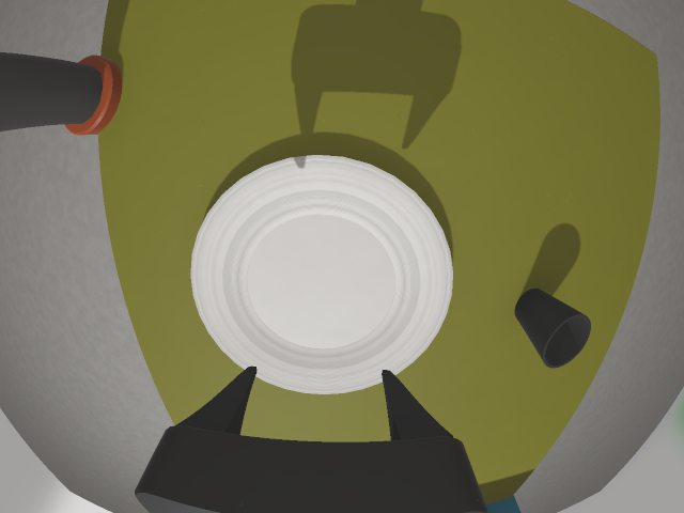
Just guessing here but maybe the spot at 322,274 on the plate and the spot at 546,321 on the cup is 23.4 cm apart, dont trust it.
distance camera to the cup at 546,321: 25.5 cm.
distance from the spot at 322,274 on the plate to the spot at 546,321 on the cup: 23.6 cm.
